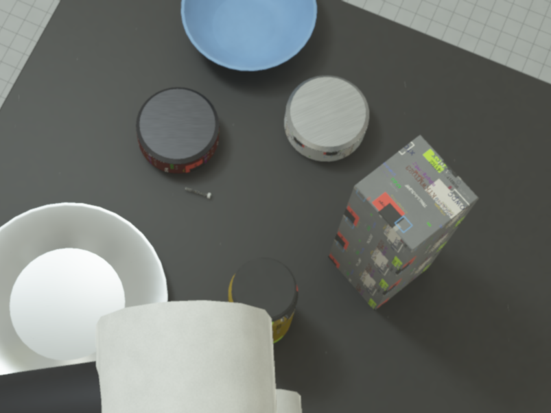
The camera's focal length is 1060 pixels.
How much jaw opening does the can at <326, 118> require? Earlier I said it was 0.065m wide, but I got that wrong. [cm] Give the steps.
Distance ≈ 107.7 cm
Endpoints: (287, 105), (365, 131)
Size in the image = sqrt((365 - 287)^2 + (131 - 105)^2) = 82 px
Physical size = distance * size in the image / focal length = 107.7 * 82 / 1060 = 8.3 cm
